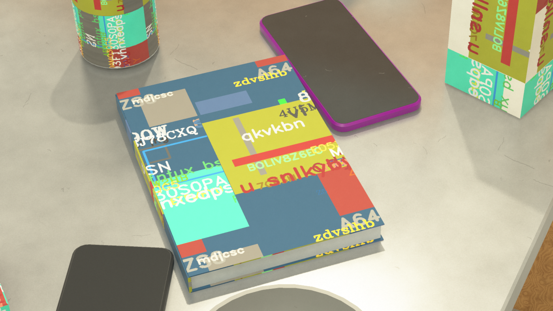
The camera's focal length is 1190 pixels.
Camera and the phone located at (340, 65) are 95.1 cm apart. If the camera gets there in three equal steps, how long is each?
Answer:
31.7 cm.
